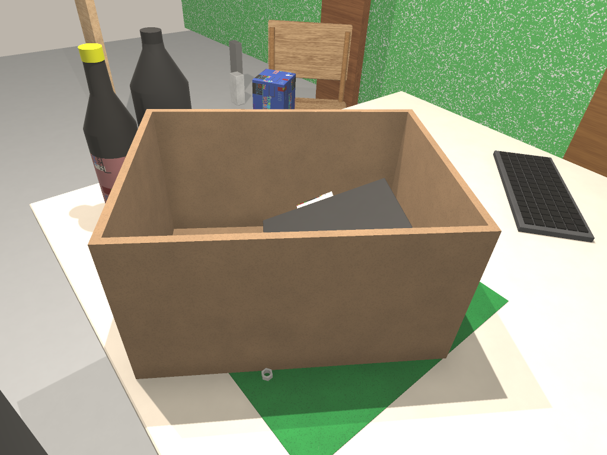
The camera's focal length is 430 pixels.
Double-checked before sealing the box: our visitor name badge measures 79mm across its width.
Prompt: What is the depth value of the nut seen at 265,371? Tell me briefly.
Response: The camera sees the nut seen at 265,371 at a depth of 538mm.

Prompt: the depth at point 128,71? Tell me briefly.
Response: The range from the camera to point 128,71 is 3842mm.

